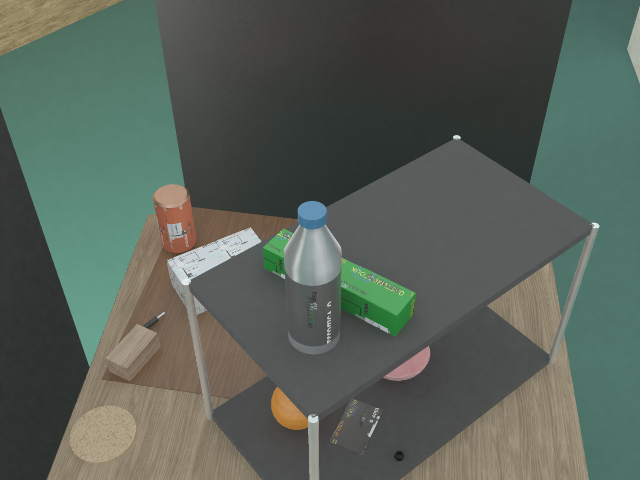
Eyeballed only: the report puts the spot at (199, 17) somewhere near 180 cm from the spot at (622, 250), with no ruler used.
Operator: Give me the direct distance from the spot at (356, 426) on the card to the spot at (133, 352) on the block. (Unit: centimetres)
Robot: About 38 cm apart.
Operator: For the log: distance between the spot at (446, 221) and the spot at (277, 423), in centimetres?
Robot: 40.5 cm or so.
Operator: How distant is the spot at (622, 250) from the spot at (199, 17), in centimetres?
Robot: Close to 163.2 cm.
